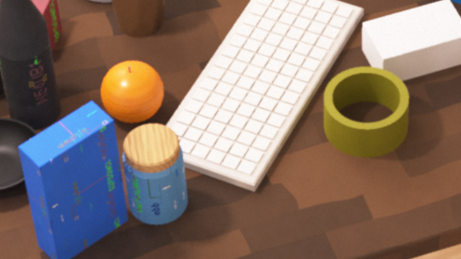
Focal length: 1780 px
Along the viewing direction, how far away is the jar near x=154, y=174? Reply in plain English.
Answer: Roughly 1.87 metres from the viewpoint.
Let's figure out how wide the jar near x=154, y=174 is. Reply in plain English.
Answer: 0.06 metres, roughly.
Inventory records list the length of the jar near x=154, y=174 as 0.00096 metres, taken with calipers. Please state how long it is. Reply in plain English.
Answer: Roughly 0.11 metres. The 0.00096 metres figure must have the wrong number or unit.
